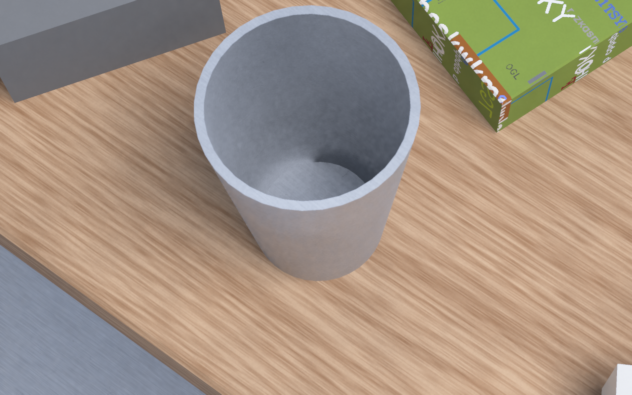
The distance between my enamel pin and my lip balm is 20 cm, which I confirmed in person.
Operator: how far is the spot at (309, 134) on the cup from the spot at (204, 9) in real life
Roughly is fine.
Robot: About 7 cm
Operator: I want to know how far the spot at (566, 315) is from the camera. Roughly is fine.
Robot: About 49 cm
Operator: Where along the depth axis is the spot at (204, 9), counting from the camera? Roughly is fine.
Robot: About 51 cm
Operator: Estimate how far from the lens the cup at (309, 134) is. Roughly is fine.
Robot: About 49 cm
